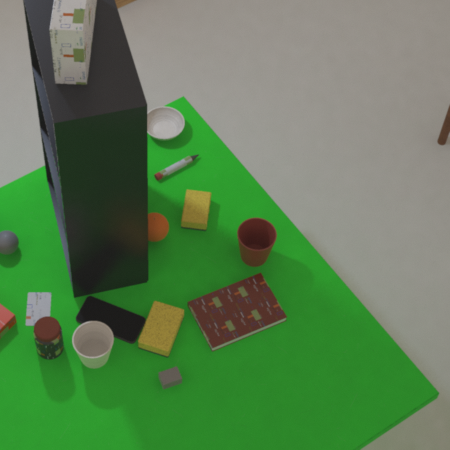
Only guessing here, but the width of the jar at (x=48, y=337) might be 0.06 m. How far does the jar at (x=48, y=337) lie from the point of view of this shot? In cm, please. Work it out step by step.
Physical size ≈ 6.0 cm
Opposite edges: (34, 339), (62, 336)
Size in pixels = √((62 - 34)² + (339 - 336)²) = 28 px
Focal length ≈ 1100 px
Depth = focal length · physical size / size in pixels = 1100 · 6.0 / 28 = 235.7 cm
